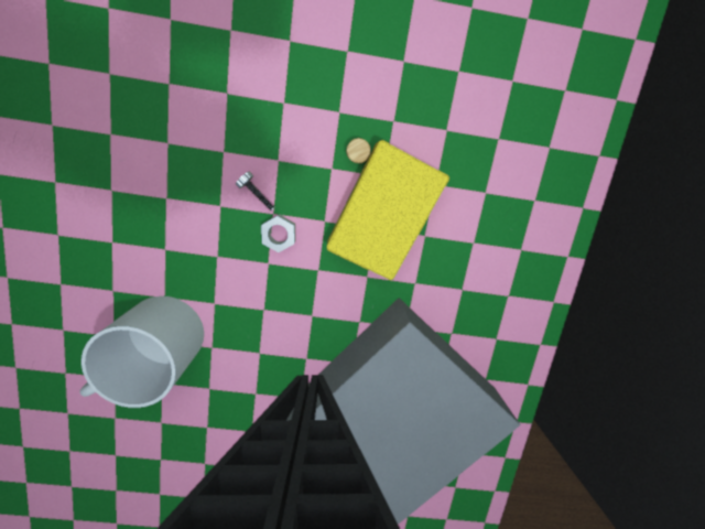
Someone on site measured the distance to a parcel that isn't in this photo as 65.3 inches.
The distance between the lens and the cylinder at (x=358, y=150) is 14 inches.
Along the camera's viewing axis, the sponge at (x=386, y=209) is 13.9 inches out.
